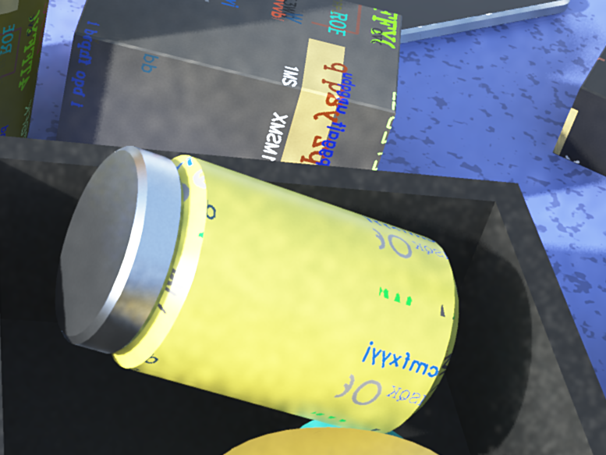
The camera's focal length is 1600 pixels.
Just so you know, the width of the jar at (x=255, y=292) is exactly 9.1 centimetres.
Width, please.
9.1 centimetres
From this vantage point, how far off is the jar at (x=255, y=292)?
64.5 centimetres
